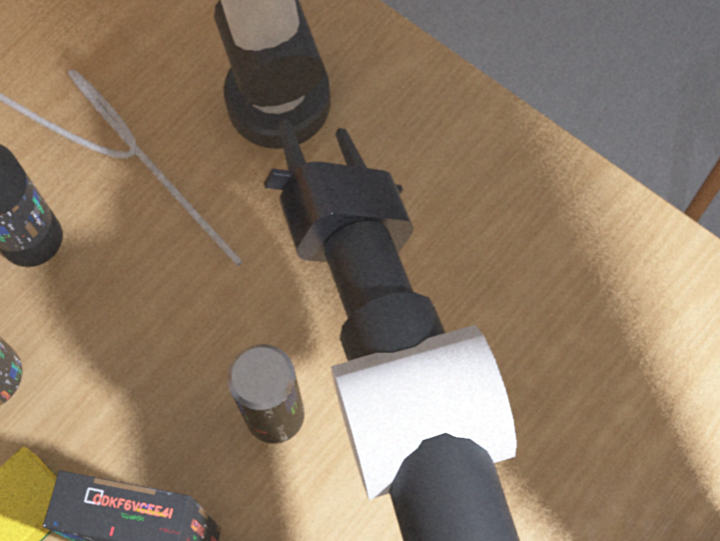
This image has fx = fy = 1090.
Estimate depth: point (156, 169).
about 1057 millimeters
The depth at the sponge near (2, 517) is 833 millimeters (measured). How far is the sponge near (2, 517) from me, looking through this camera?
833 millimeters
